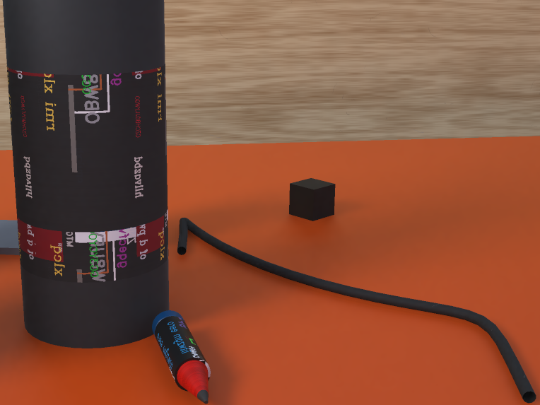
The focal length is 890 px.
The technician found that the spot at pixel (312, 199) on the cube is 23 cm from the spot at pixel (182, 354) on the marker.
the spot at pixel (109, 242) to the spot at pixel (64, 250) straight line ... 2 cm
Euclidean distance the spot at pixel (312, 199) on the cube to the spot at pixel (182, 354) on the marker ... 23 cm
